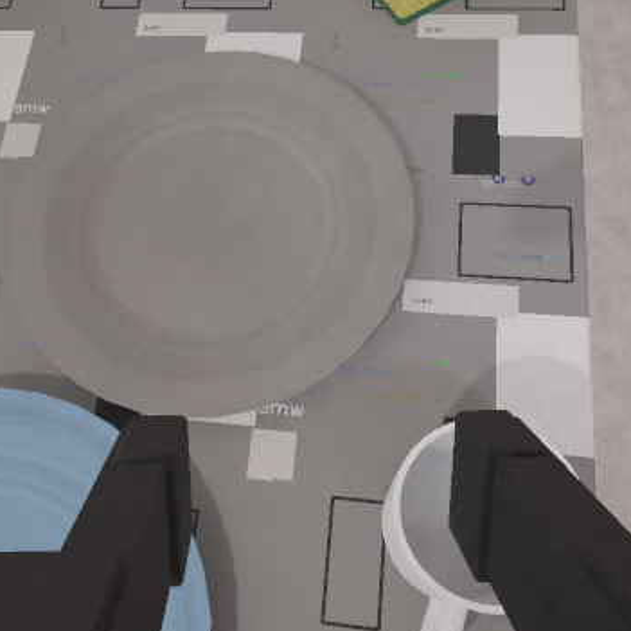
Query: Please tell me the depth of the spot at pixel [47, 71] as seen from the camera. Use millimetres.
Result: 470 mm
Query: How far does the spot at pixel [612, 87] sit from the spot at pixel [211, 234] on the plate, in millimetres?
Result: 1420 mm
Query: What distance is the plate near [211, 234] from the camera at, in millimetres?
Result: 412 mm
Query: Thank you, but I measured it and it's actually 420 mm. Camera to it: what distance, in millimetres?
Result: 420 mm
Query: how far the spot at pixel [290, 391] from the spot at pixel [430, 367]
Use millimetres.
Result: 82 mm
